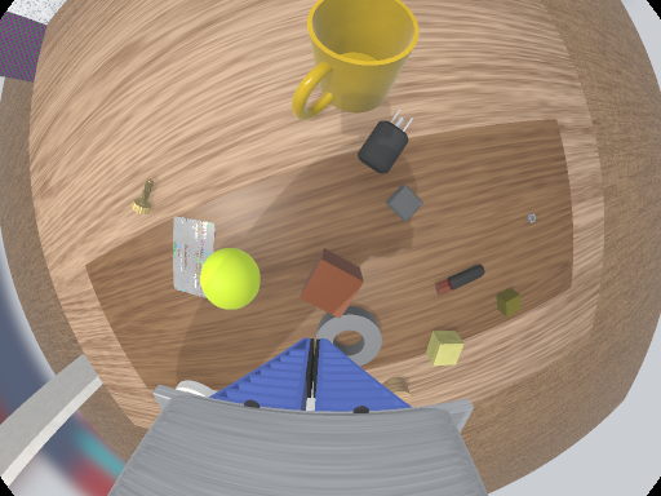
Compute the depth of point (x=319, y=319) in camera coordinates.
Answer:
10 inches
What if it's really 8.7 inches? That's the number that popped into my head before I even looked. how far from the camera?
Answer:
10 inches
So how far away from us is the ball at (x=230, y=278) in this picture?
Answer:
7.5 inches
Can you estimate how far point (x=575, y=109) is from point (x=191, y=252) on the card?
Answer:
20.6 inches
